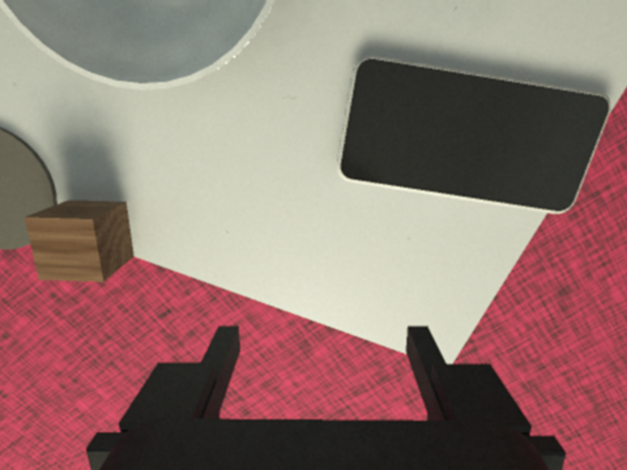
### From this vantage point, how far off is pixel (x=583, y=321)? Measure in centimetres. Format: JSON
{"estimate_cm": 28}

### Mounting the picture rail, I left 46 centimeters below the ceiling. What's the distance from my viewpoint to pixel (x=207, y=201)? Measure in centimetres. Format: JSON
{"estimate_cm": 26}

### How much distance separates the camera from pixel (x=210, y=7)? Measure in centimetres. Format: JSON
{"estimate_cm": 22}

